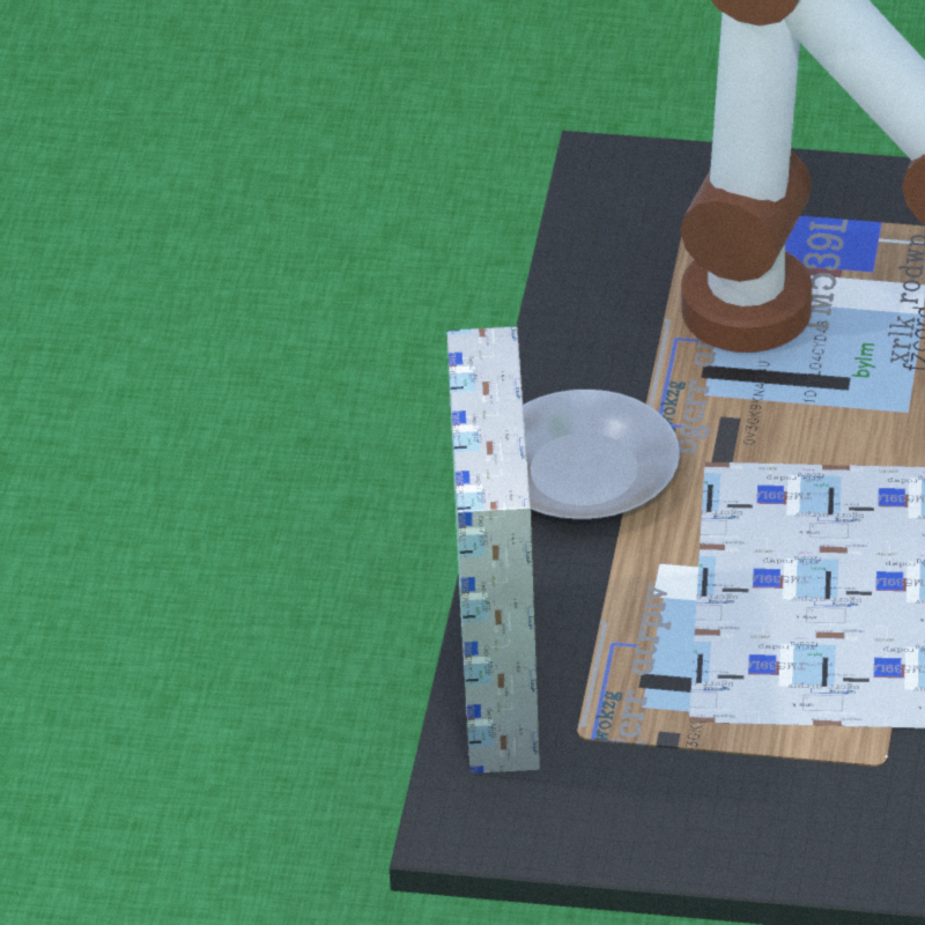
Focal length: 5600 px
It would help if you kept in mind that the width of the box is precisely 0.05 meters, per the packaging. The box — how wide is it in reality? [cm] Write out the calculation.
Real size = 5.0 cm (your figure)
So the width is 5.0 cm.
